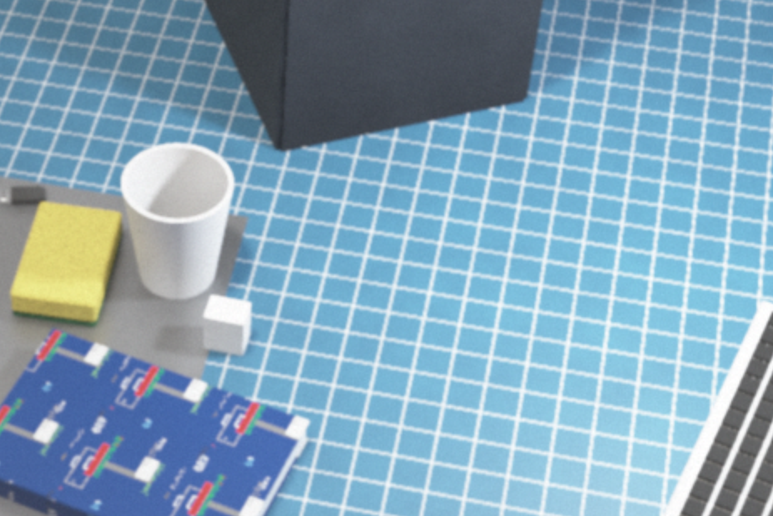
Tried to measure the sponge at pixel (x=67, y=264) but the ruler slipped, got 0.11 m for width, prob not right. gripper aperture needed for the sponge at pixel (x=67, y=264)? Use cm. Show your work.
Depth: about 172.5 cm
Endpoints: (24, 251), (109, 276)
Apparent span = sqrt((109 - 24)^2 + (276 - 251)^2) = 89 px
Focal length: about 2140 px
Actual span = depth * apparent span / focal length = 172.5 * 89 / 2140 = 7.2 cm
